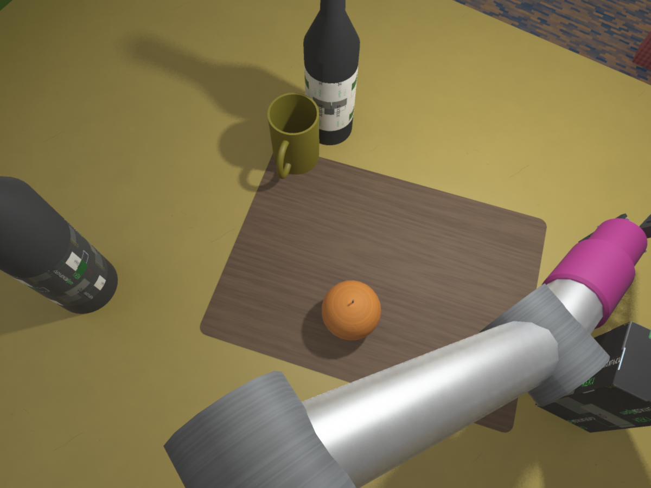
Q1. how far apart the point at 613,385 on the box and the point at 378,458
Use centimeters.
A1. Around 31.8 cm, point to point.

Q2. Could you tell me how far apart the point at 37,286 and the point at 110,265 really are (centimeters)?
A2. About 13 cm, straight-line.

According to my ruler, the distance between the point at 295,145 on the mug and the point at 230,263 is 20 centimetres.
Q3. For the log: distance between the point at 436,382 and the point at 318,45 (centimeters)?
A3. 47.5 cm

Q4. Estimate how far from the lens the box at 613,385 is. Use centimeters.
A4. The depth is 51.3 cm.

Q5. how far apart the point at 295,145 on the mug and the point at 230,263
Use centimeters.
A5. 20 cm

